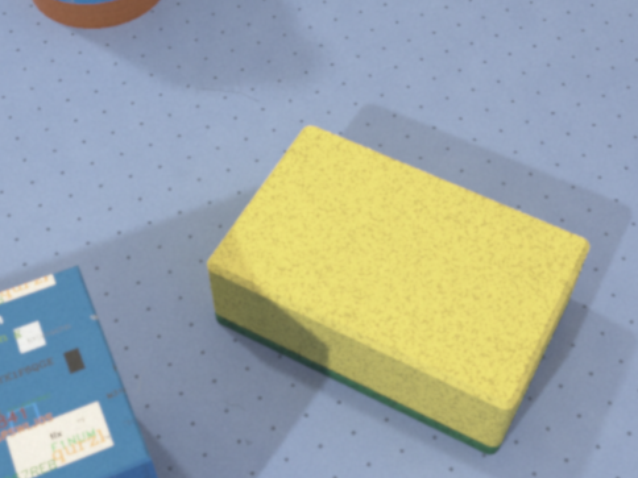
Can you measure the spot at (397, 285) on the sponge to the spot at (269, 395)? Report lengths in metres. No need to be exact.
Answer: Somewhere around 0.06 m.
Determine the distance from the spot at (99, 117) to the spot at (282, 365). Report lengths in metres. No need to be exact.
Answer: They're about 0.14 m apart.
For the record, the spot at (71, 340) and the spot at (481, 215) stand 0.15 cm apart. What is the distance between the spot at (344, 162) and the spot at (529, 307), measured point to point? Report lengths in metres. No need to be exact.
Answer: Estimated: 0.08 m.
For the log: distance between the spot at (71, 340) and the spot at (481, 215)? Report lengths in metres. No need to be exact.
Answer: Roughly 0.15 m. The 0.15 cm figure must have the wrong number or unit.
